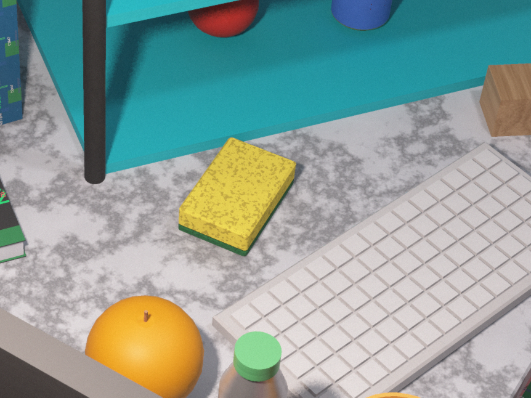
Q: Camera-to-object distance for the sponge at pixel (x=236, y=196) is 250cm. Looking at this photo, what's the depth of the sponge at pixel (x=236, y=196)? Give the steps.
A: Distance from the camera ≈ 250.0 cm (your figure)
No estimate is needed, so the answer is 250.0 cm.
